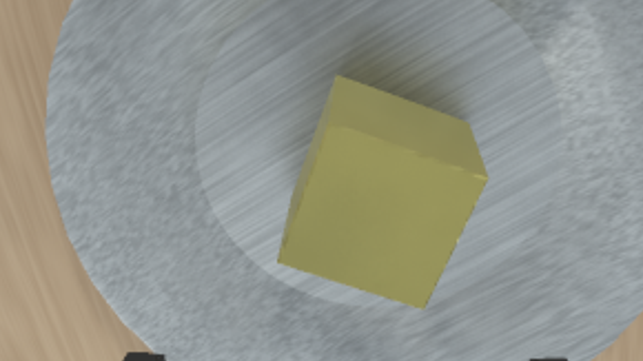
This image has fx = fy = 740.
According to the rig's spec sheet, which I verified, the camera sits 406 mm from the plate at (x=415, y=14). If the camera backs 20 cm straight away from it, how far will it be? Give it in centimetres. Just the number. 60.6
